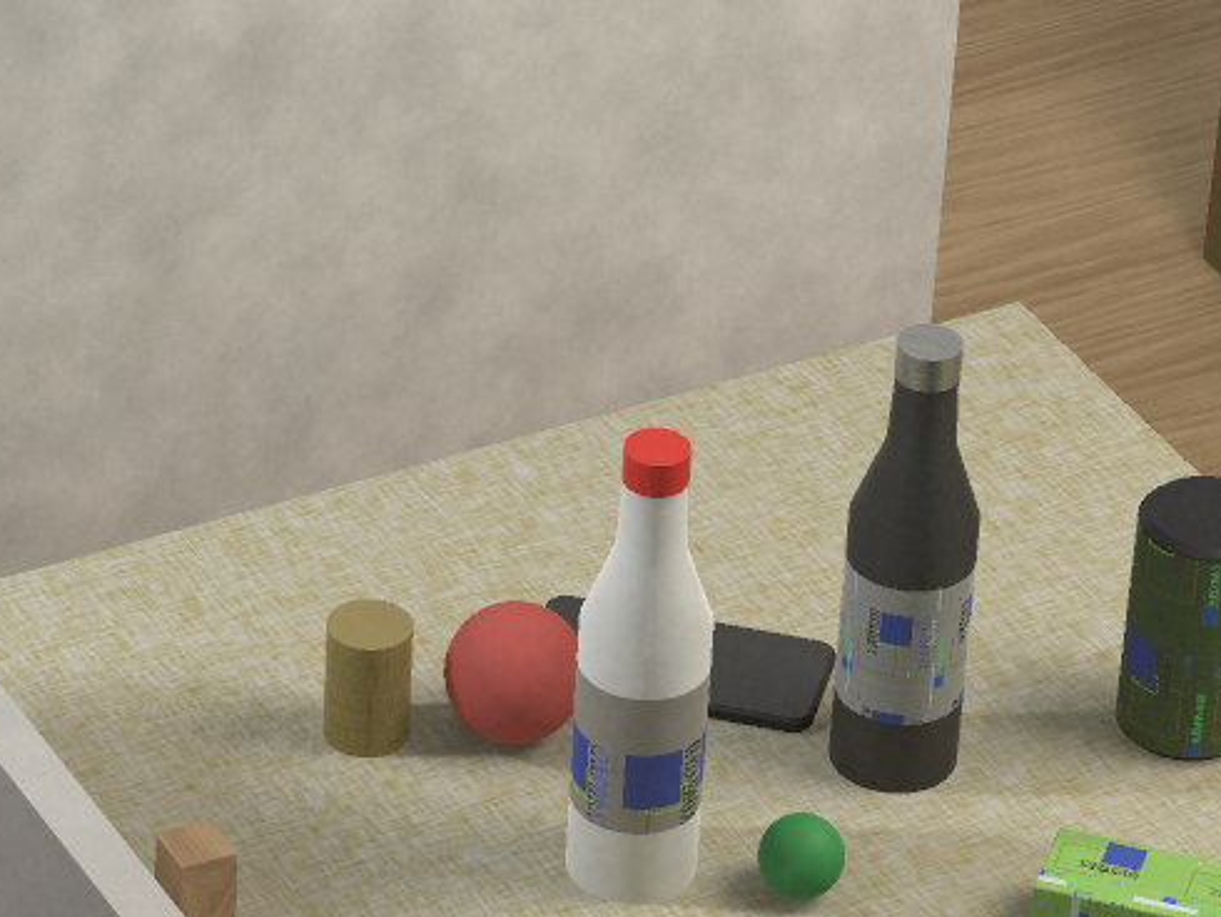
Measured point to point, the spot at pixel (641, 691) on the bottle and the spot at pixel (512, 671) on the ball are 13 centimeters apart.
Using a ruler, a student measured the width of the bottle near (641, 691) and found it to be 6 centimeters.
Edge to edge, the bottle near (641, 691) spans 6 centimeters.
